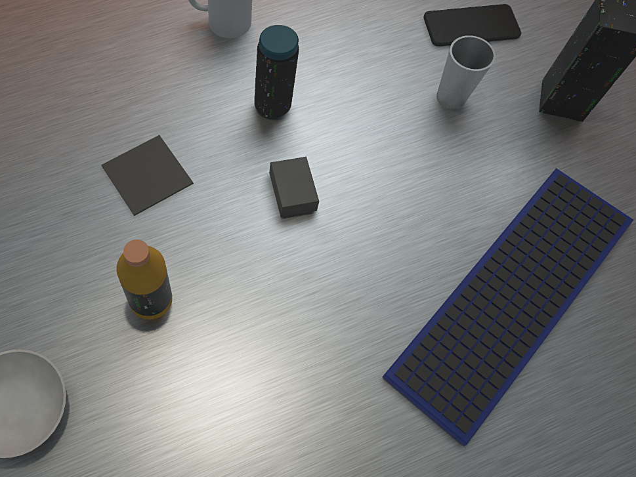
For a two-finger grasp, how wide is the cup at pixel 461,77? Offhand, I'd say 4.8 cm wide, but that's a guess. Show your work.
Depth ≈ 98.9 cm
Opposite edges: (446, 61), (478, 83)
Size in the image = √((478 - 446)² + (83 - 61)²) = 39 px
Focal length ≈ 660 px
Physical size = depth × size in the image / focal length = 98.9 × 39 / 660 = 5.8 cm
